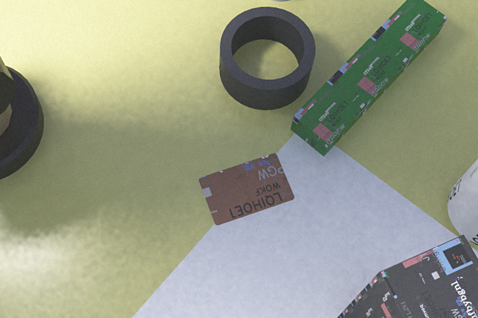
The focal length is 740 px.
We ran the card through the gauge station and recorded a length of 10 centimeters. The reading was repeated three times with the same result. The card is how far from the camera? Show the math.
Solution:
True size = 10.0 cm (as stated)
Edge pixels: (206, 202), (285, 175)
Size in the image = sqrt((285 - 206)**2 + (202 - 175)**2) = 83 px
Depth = focal length * true size / size in the image = 740 * 10.0 / 83 = 89.2 cm
